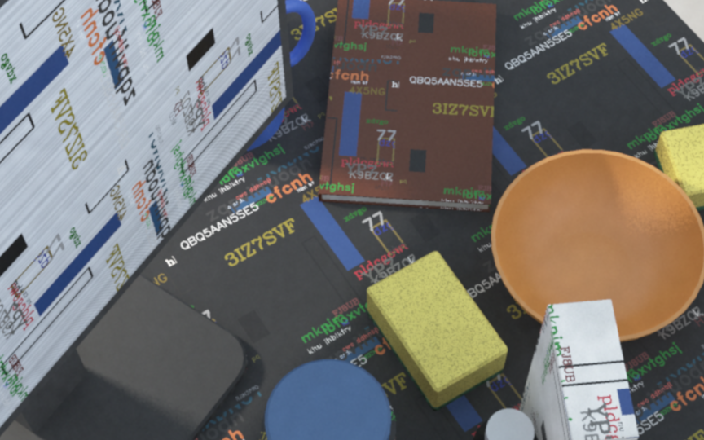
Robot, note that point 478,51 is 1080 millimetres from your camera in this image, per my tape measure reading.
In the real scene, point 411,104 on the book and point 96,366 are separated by 315 millimetres, point to point.
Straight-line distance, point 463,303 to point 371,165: 147 millimetres.
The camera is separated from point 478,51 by 1080 millimetres.
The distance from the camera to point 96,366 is 952 millimetres.
